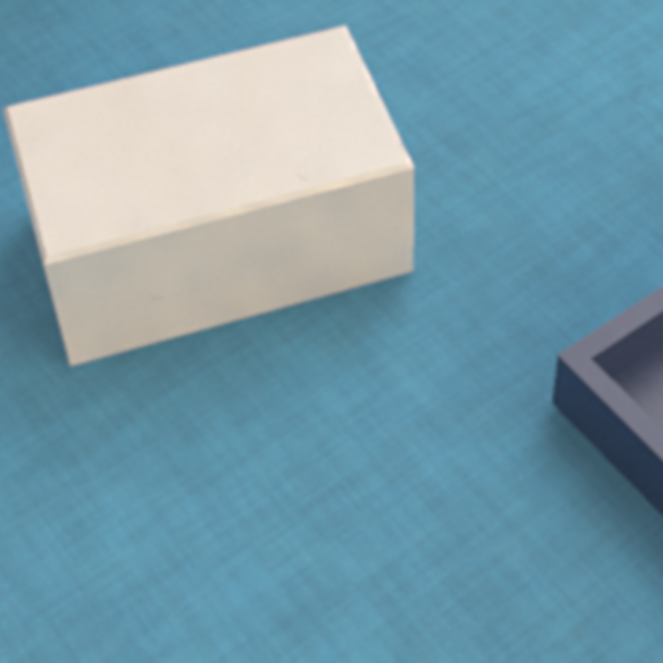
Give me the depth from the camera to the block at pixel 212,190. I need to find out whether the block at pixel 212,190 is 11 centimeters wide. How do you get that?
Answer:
Physical span: about 6.1 cm
Opposite edges: (36, 237), (400, 141)
Span in the image = sqrt((400 - 36)^2 + (237 - 141)^2) = 376 px
Focal length: about 1600 px
Distance from the camera = focal length * physical span / span in the image = 1600 * 6.1 / 376 = 26.0 cm
